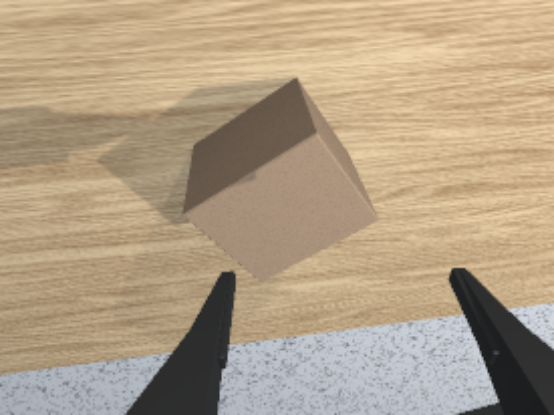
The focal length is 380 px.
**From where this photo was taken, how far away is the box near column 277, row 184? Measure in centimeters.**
Roughly 17.8 centimetres from the viewpoint.

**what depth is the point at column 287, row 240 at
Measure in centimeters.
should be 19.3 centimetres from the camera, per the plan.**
The depth is 20.3 centimetres.

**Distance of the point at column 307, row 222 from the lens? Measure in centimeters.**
Approximately 19.6 centimetres.

